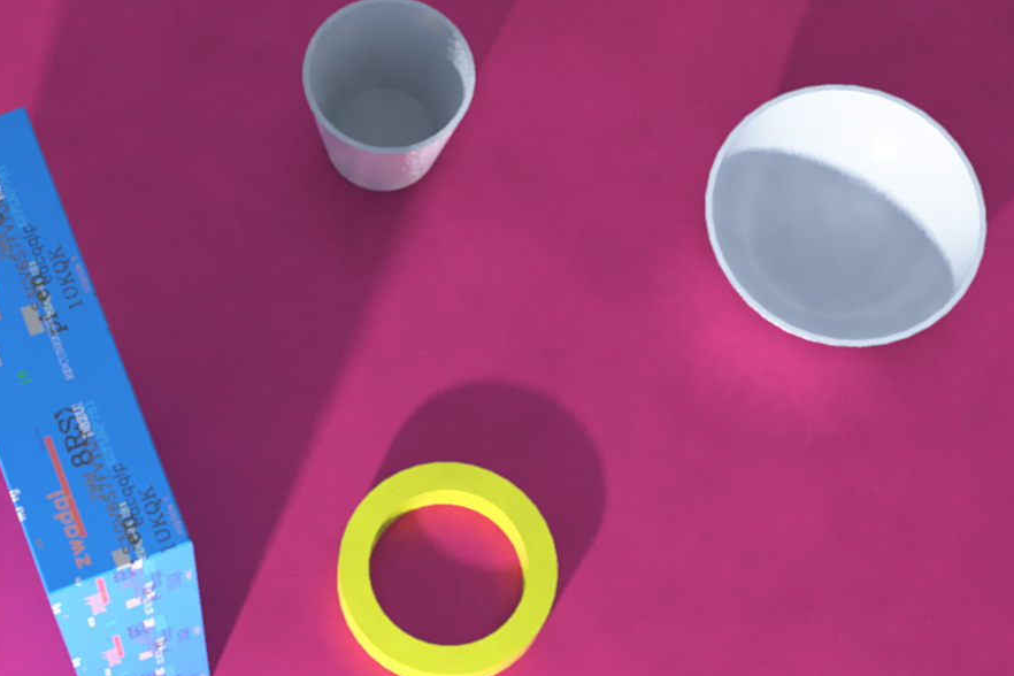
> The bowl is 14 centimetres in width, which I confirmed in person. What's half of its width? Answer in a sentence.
That would be 7 centimetres.
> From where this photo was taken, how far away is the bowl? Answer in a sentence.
The camera is 133.8 centimetres from the bowl.
